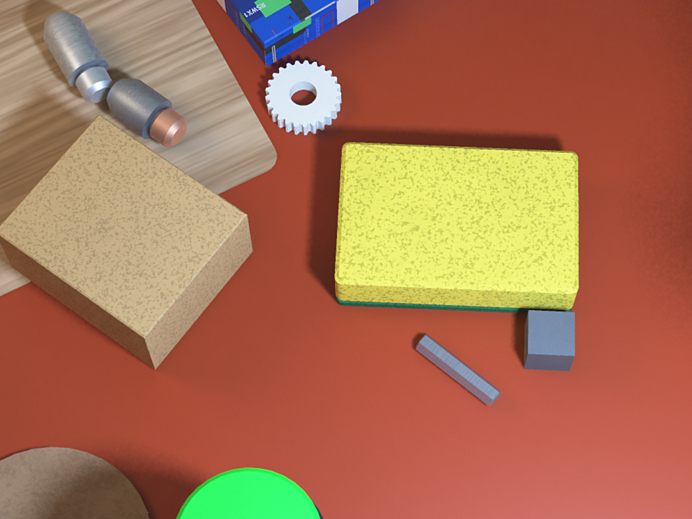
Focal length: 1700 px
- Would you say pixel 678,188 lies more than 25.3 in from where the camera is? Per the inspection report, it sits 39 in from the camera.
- Yes.
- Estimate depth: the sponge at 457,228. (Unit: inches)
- 37.1 in.
